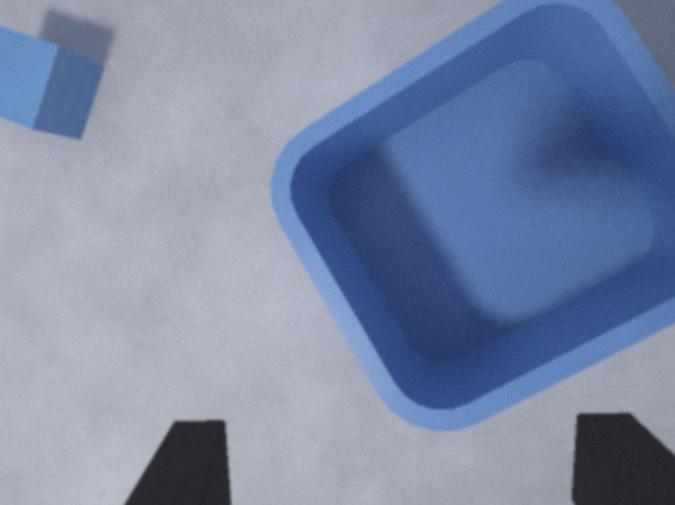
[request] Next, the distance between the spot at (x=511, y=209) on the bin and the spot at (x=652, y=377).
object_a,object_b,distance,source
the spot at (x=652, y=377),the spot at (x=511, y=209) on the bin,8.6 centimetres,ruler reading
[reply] 8.6 centimetres
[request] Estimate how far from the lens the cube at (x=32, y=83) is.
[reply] ~26.2 centimetres
